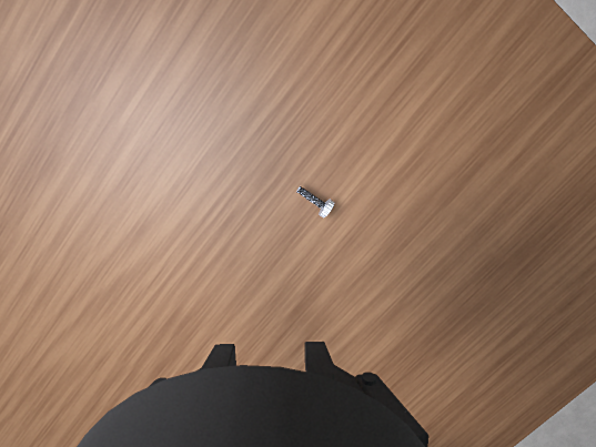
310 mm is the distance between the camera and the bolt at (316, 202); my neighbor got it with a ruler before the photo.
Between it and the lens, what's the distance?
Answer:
The stated value is 310 mm.
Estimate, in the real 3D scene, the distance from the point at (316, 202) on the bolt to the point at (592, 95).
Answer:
It comes to 279 mm.
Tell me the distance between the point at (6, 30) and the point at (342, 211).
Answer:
Straight line: 363 mm.
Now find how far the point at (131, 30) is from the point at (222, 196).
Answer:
Straight line: 174 mm.
